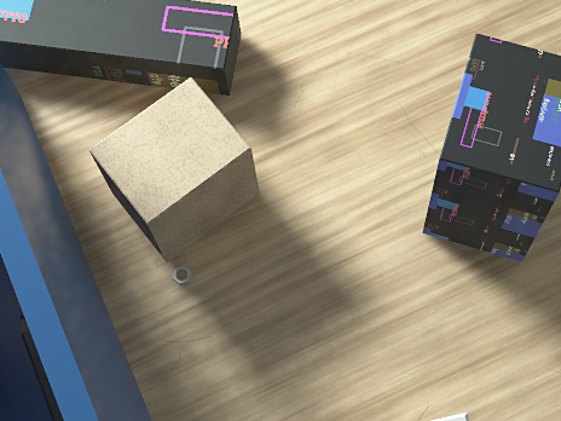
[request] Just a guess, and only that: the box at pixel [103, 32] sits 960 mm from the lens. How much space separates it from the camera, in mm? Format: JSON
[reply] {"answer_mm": 689}
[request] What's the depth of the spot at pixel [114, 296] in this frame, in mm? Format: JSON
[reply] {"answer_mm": 676}
